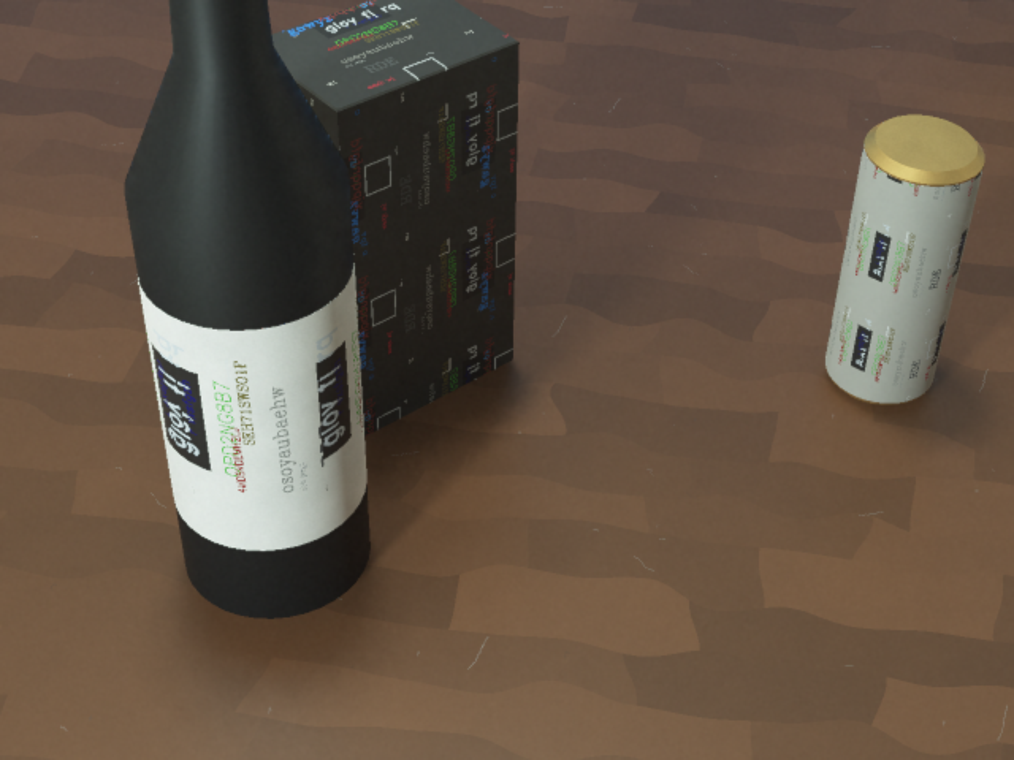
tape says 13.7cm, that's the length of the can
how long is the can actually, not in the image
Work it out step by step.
Physical size = 13.7 cm (as stated)
Answer: 13.7 cm
